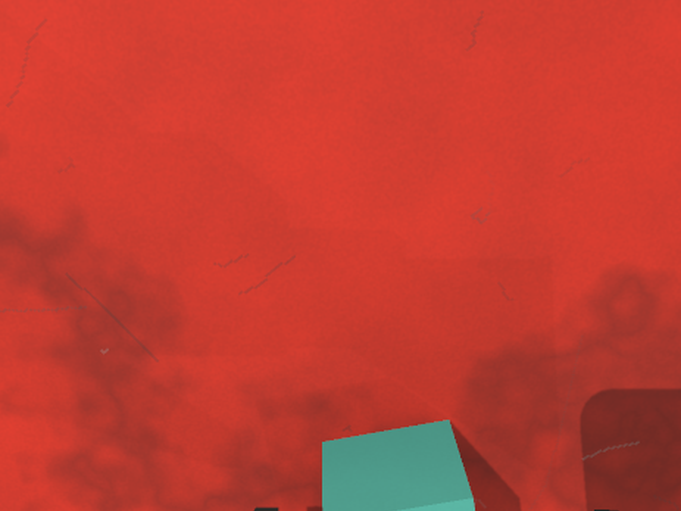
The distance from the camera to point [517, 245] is 15.7 cm.
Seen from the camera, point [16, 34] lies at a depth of 14.2 cm.
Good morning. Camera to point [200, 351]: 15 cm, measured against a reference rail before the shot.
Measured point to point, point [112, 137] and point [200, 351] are 4.3 cm apart.
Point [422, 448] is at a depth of 14.8 cm.
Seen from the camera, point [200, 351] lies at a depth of 15 cm.
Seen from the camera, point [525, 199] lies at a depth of 14.2 cm.
